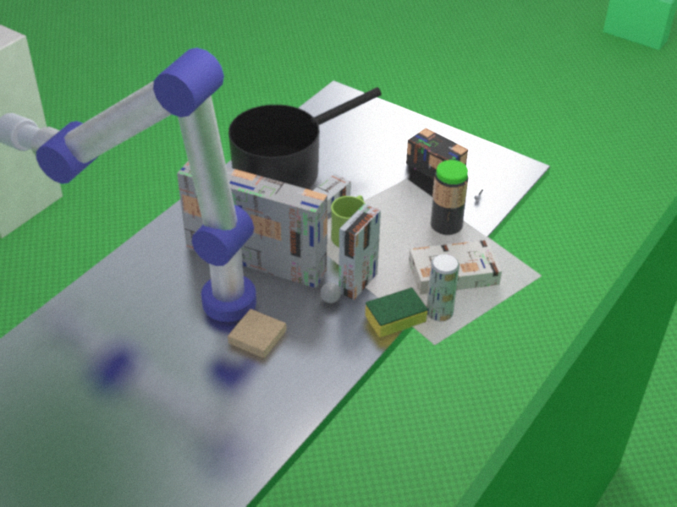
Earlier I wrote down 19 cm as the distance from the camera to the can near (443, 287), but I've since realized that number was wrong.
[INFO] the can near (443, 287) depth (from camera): 184 cm
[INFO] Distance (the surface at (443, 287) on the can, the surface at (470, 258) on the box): 17 cm
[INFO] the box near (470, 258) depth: 199 cm
